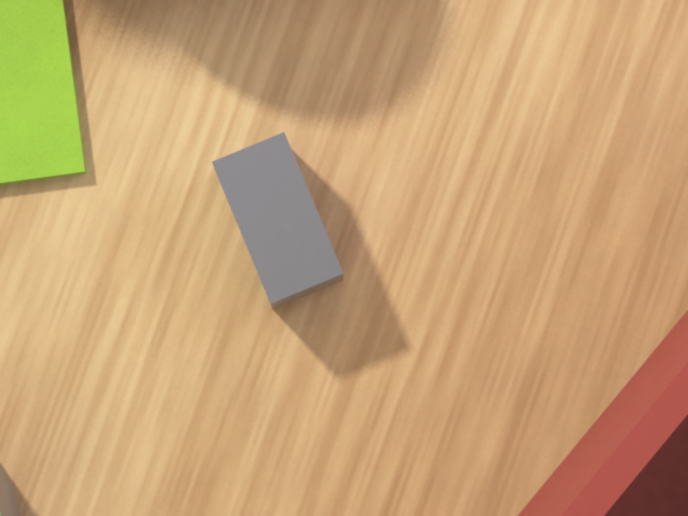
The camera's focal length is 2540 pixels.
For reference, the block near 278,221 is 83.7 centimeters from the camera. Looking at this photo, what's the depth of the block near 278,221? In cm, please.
83.7
